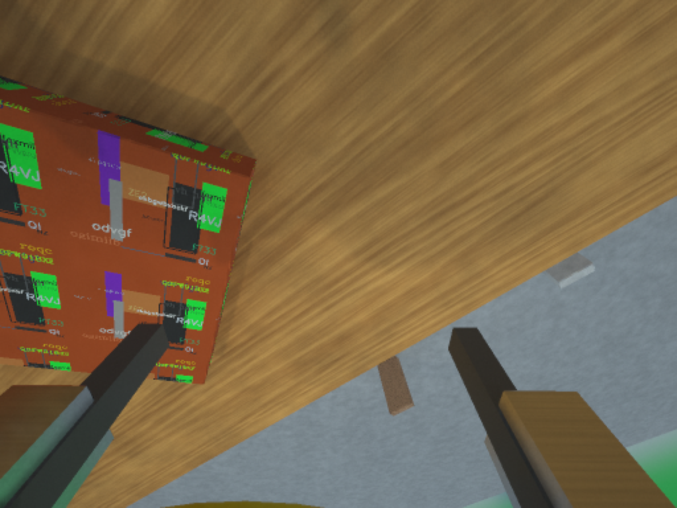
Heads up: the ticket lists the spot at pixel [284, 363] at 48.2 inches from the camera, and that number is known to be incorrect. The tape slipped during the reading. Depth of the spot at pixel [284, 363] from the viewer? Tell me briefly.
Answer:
The depth is 10.2 inches.
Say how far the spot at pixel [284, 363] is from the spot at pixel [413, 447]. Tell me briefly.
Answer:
I'd say 104.5 inches.
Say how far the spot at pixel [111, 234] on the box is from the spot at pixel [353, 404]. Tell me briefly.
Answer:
Straight line: 79.2 inches.
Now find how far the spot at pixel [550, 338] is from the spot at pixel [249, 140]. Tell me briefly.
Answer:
It comes to 83.6 inches.
